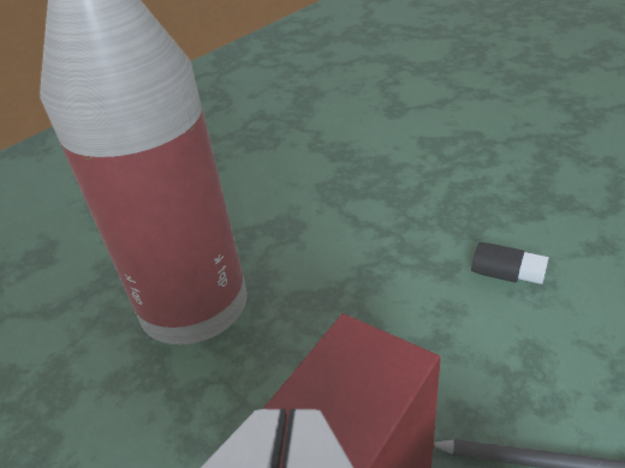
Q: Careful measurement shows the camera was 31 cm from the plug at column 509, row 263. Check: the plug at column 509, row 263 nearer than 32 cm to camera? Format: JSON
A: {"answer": true}
